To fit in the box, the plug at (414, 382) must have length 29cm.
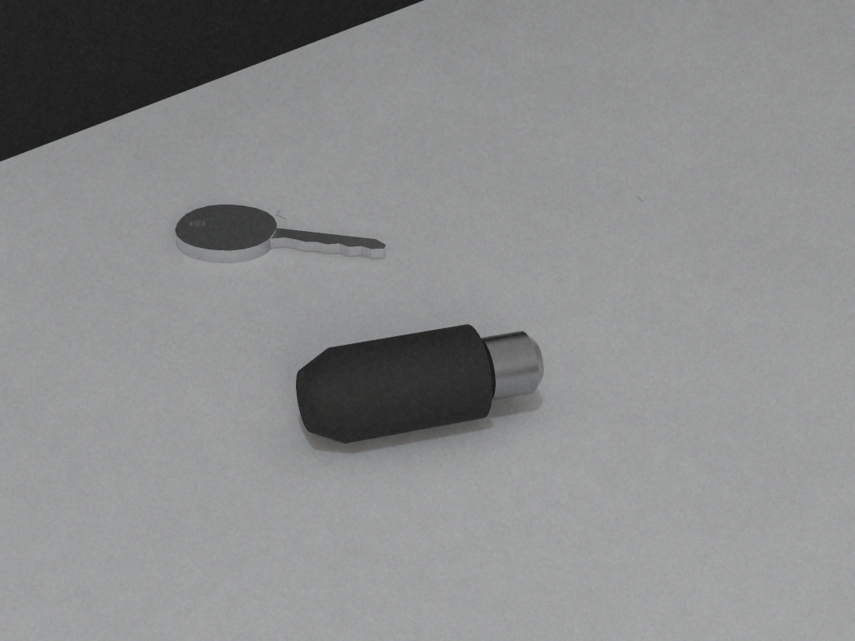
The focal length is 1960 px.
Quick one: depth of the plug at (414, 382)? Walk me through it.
Real span ≈ 5.3 cm
Endpoints: (297, 402), (541, 358)
Apparent span = √((541 − 297)² + (402 − 358)²) = 248 px
Distance from the camera = focal length × real span ÷ apparent span = 1960 × 5.3 ÷ 248 = 41.9 cm
